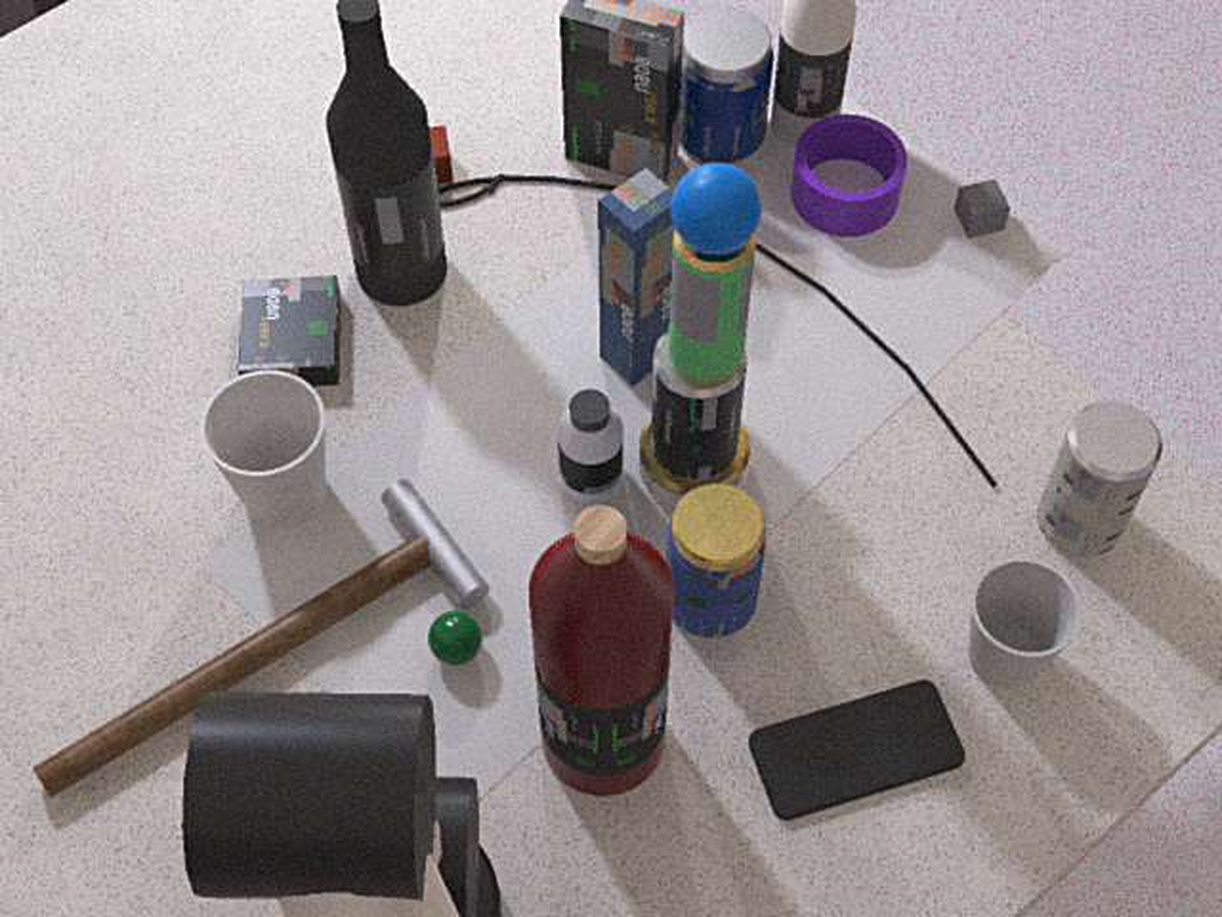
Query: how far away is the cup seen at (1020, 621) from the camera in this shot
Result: ~1329 mm
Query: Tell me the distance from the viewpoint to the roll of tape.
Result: ~1553 mm
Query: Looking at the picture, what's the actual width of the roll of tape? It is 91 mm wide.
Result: 91 mm
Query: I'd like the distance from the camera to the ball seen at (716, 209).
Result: ~1109 mm
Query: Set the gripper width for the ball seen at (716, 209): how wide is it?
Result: ~54 mm
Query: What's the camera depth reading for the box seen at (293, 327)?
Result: ~1447 mm
